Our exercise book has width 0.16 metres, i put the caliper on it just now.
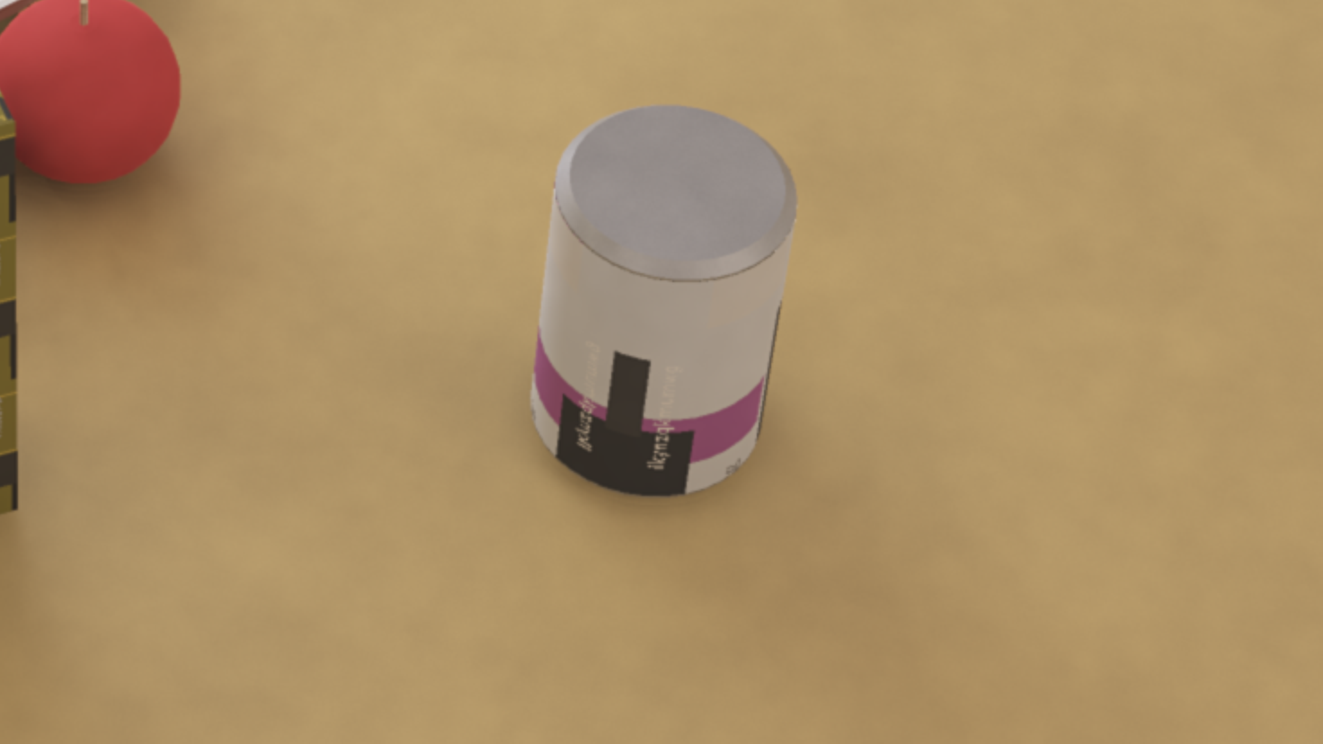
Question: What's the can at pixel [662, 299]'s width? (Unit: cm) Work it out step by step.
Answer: Distance ≈ 141.9 cm
Opposite edges: (543, 288), (778, 314)
Apparent span = √((778 − 543)² + (314 − 288)²) = 236 px
Focal length ≈ 4610 px
True span = distance × apparent span / focal length = 141.9 × 236 / 4610 = 7.3 cm
